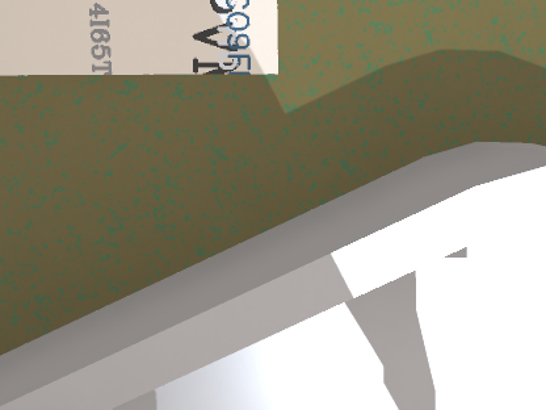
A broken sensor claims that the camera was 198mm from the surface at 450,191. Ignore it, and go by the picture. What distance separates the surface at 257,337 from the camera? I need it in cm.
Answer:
10.1 cm
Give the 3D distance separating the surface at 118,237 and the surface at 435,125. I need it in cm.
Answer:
7.2 cm
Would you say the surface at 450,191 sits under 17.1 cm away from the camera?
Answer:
yes
